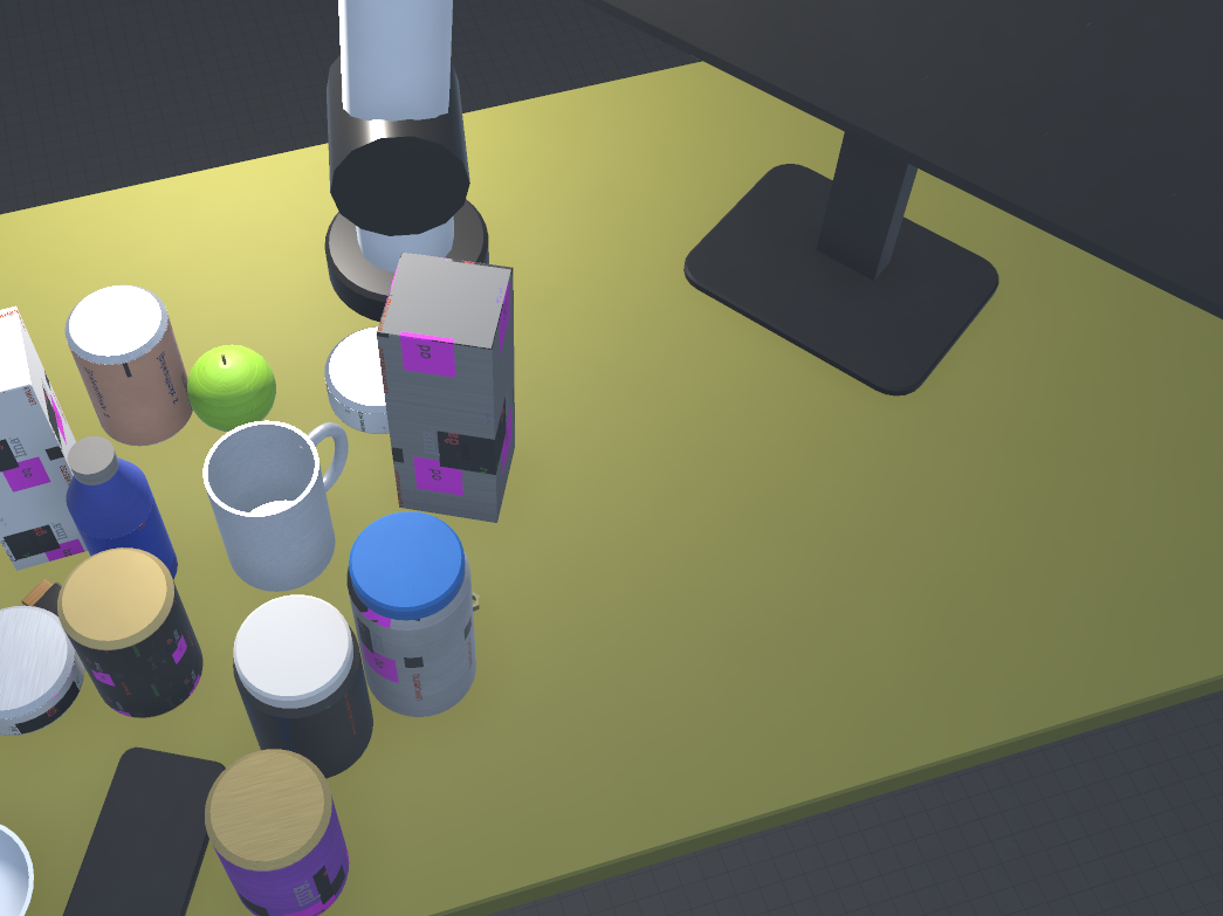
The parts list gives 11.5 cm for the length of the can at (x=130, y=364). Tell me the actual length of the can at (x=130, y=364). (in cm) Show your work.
Actual size ≈ 11.5 cm (as stated)
There's nothing to calculate: the length is 11.5 cm.
